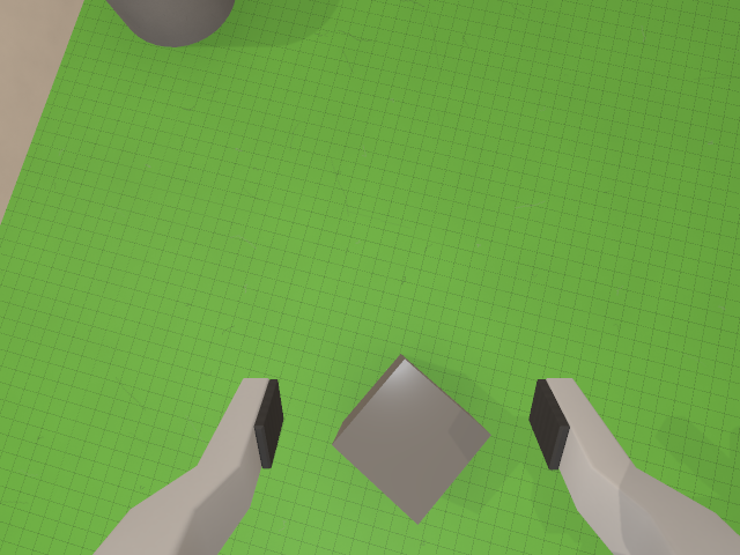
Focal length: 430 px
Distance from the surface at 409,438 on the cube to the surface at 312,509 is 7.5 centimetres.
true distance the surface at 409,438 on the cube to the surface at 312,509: 7.5 centimetres.
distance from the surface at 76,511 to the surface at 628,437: 26.6 centimetres.
